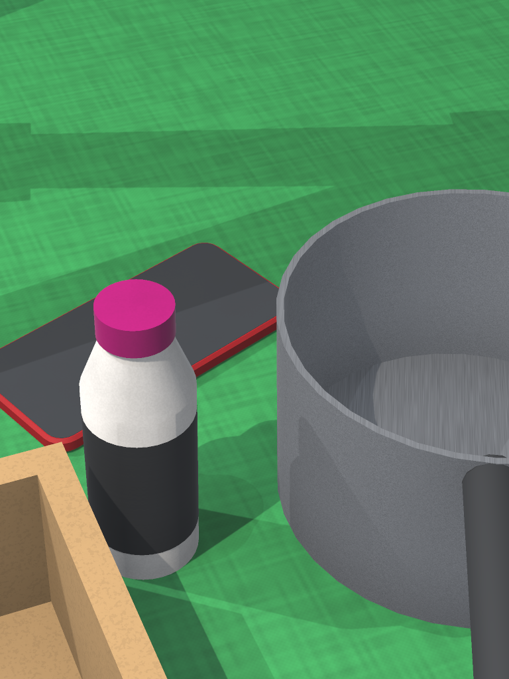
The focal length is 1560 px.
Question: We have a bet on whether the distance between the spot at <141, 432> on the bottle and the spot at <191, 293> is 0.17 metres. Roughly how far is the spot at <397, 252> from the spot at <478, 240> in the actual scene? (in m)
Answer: 0.037

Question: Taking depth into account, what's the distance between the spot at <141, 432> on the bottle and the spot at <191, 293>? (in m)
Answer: 0.192

